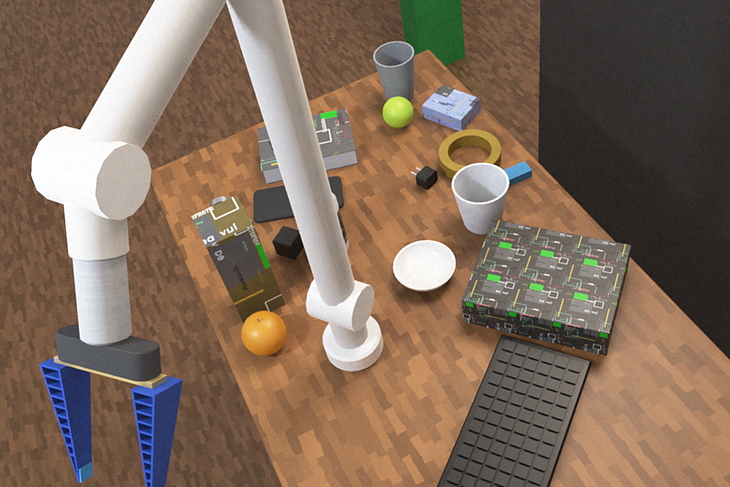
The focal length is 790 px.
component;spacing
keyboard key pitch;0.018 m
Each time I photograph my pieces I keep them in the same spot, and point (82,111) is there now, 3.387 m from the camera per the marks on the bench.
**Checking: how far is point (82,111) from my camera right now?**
3.387 m

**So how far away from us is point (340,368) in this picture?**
Around 1.335 m

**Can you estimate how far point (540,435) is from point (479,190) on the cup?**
Around 0.495 m

